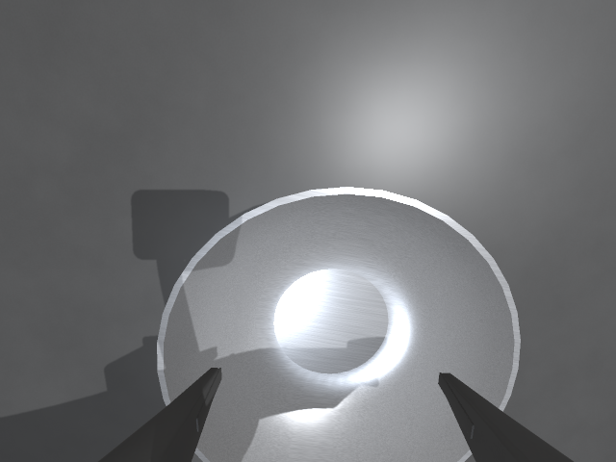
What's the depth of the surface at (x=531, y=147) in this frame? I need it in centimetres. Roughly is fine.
around 16 centimeters

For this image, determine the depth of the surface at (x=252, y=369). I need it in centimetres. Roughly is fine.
around 18 centimeters

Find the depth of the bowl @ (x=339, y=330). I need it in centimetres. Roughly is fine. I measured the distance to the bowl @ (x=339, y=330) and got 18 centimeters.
18 centimeters

